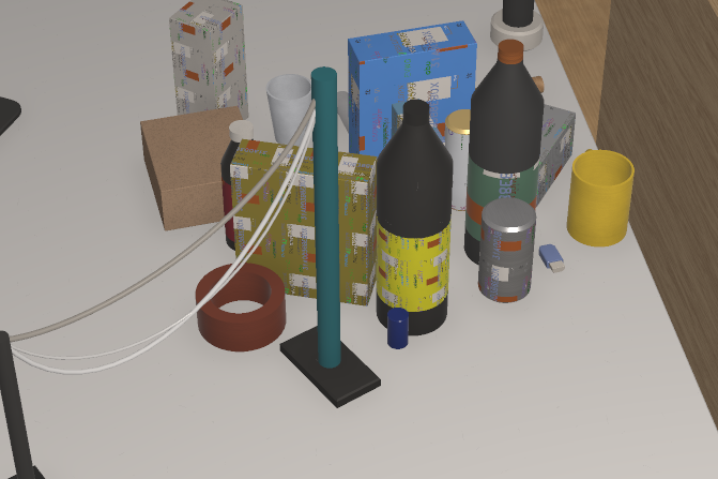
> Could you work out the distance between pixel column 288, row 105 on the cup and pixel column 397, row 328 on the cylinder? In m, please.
0.42 metres
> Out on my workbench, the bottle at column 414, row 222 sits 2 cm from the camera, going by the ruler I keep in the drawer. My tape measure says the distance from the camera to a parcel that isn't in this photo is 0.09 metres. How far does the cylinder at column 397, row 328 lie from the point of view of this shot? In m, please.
2.04 metres
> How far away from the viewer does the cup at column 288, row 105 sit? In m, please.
2.32 metres
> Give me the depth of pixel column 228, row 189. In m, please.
2.15 metres
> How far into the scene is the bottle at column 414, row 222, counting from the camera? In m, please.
Roughly 1.97 metres. The 2 cm figure must have the wrong number or unit.
